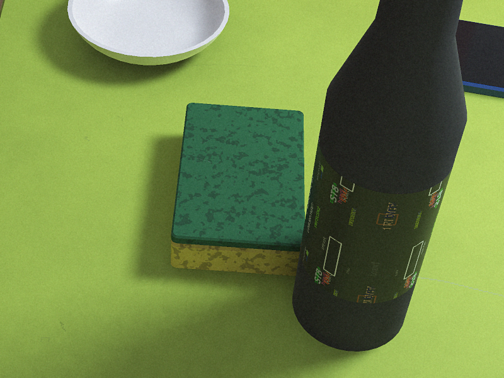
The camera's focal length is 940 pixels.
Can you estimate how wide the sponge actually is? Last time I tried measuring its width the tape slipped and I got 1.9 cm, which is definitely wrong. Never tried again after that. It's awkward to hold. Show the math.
Depth ~ 51.0 cm
Edges: (177, 184), (303, 194)
Size in pixels = sqrt((303 - 177)**2 + (194 - 184)**2) = 126 px
Actual size = depth * size in pixels / focal length = 51.0 * 126 / 940 = 6.8 cm
